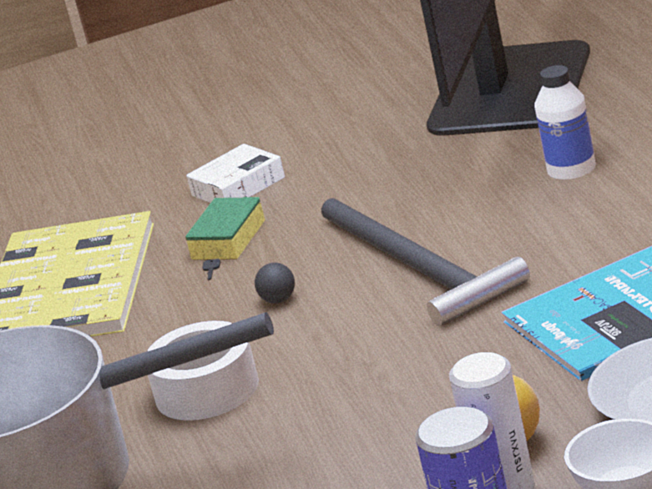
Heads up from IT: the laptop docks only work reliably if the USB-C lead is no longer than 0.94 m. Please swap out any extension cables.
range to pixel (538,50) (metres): 2.85
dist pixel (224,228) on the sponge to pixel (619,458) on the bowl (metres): 0.66
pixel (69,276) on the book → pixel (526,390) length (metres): 0.67
